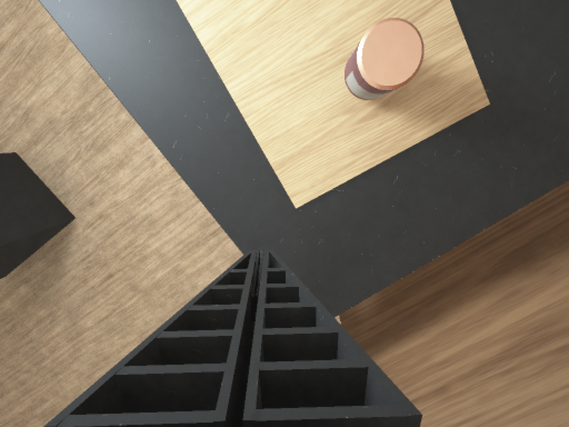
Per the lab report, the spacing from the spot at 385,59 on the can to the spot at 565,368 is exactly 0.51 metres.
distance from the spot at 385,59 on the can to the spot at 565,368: 0.51 metres.
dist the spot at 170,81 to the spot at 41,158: 1.147 metres.
